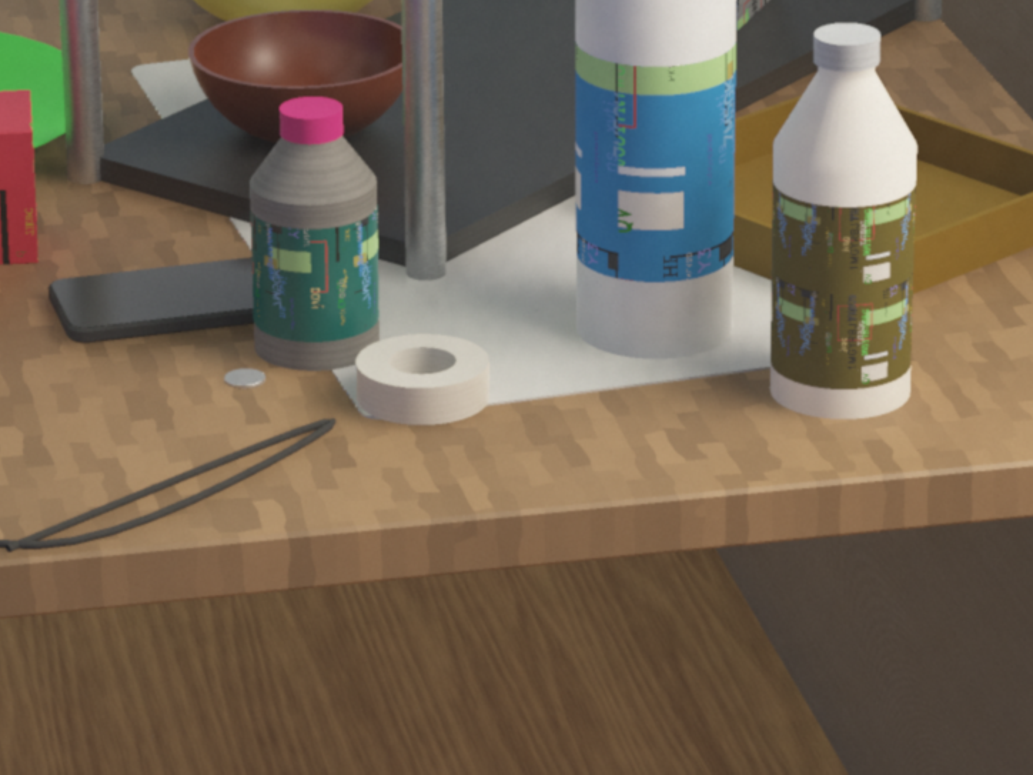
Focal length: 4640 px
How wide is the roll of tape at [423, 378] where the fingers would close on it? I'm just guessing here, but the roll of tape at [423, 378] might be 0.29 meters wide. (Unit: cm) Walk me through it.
Depth ≈ 218.1 cm
Opposite edges: (357, 379), (488, 379)
Apparent size = 488 − 357 = 131 px
Actual size = depth × apparent size / focal length = 218.1 × 131 / 4640 = 6.2 cm
